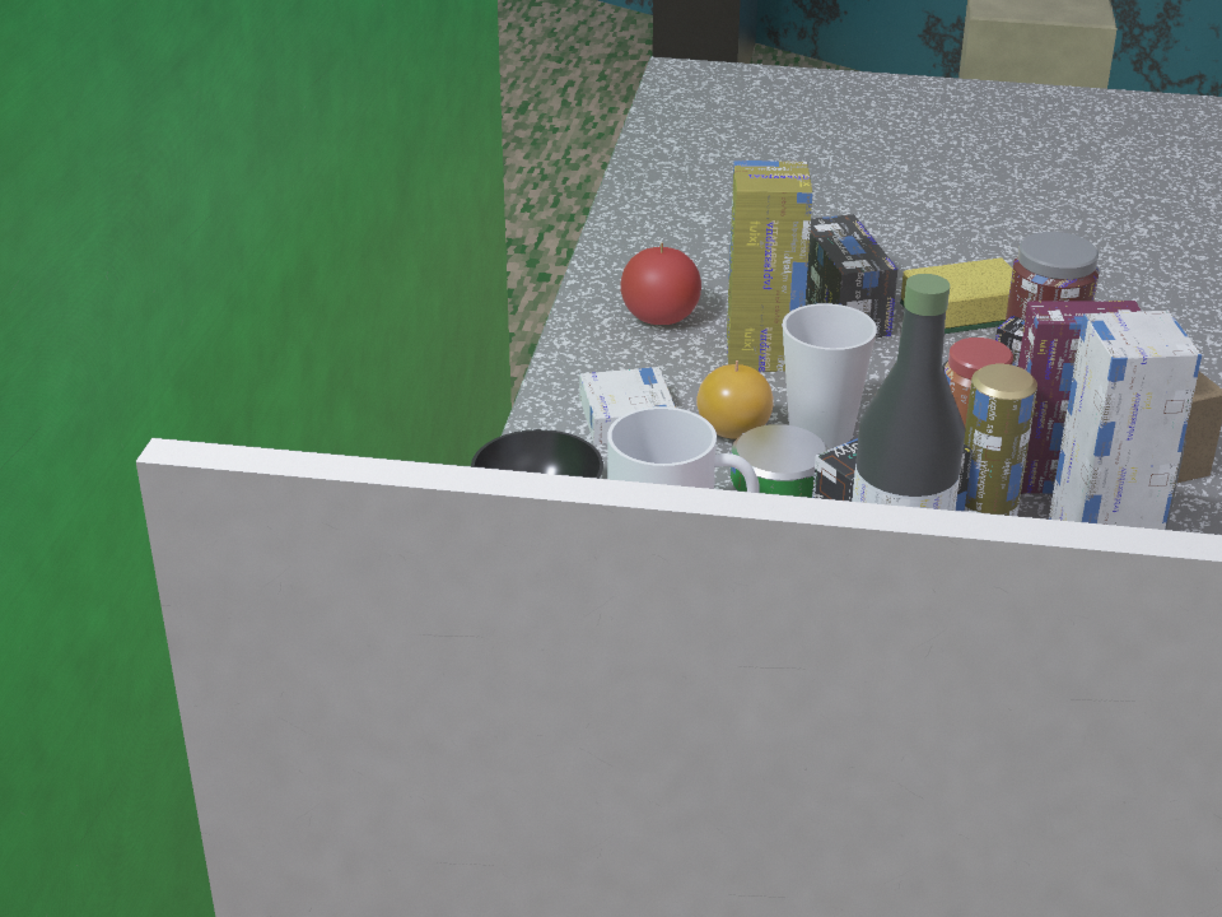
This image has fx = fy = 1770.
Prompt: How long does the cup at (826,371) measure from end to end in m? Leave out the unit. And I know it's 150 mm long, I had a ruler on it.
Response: 0.15

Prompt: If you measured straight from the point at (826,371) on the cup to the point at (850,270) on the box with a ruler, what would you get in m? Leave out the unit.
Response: 0.27

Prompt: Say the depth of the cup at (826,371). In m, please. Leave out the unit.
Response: 1.99

